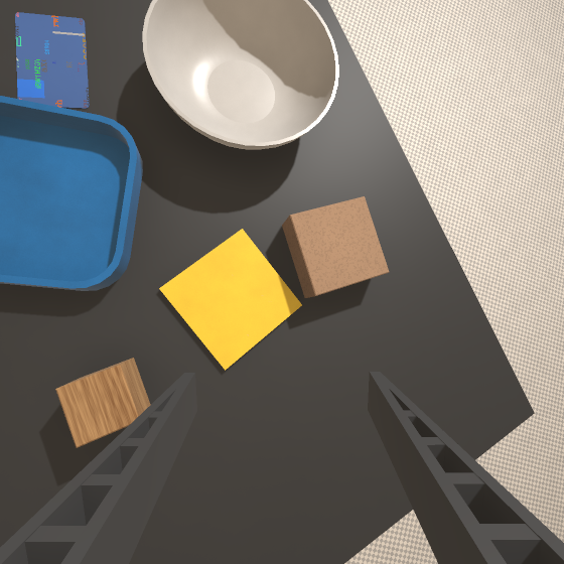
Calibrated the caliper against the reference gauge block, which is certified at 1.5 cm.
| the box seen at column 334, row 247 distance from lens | 28 cm |
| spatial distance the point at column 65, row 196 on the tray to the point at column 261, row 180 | 17 cm |
